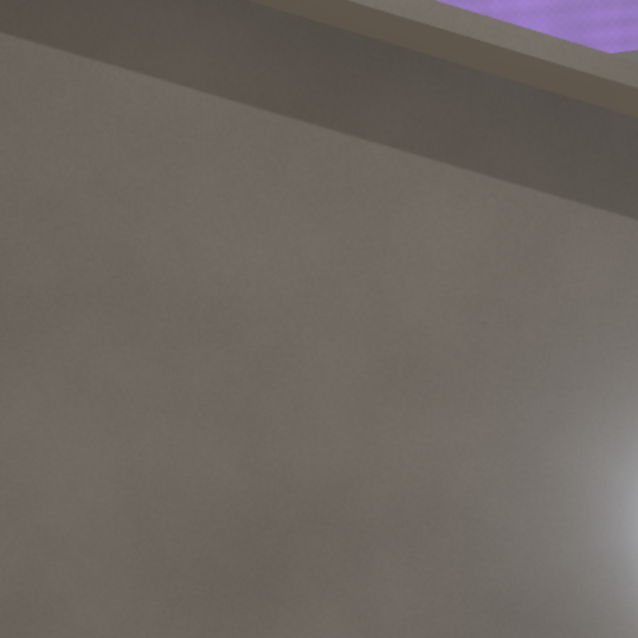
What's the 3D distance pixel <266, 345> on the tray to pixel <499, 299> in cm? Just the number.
4.7
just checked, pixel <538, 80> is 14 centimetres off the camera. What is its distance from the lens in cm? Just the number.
14
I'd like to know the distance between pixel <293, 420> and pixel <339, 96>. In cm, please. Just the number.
6.4
